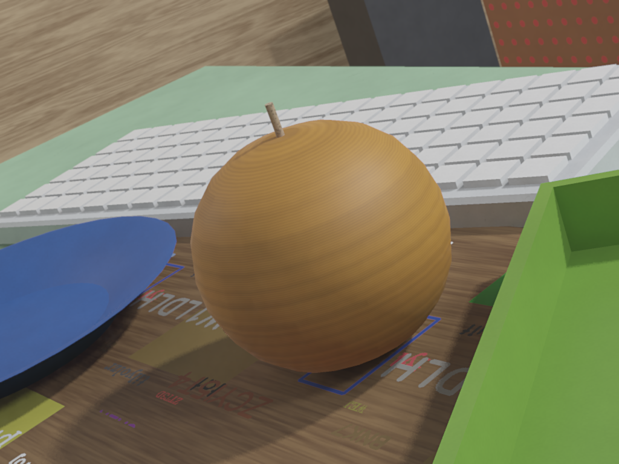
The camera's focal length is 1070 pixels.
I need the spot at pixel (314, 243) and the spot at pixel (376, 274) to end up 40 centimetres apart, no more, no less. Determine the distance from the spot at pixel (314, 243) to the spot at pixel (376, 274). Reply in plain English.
From the spot at pixel (314, 243) to the spot at pixel (376, 274) it is 1.9 centimetres.
